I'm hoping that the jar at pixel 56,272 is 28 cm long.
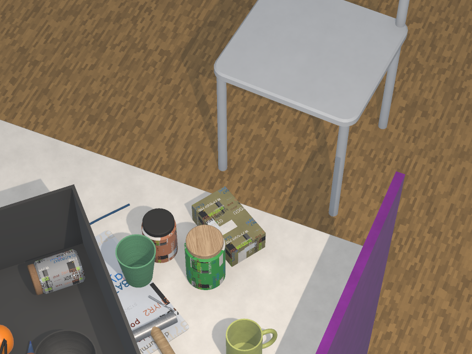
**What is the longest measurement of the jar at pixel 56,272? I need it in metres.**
about 0.11 m

